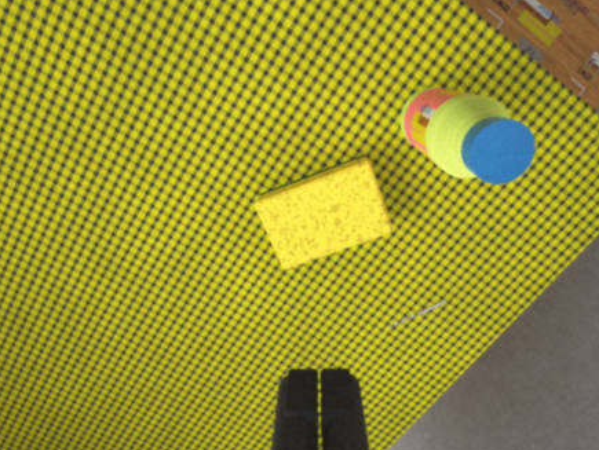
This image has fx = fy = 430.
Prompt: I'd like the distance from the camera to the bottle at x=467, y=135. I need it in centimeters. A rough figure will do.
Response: 21 centimeters

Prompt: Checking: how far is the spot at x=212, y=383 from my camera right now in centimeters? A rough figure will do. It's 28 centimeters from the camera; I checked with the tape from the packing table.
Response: 28 centimeters

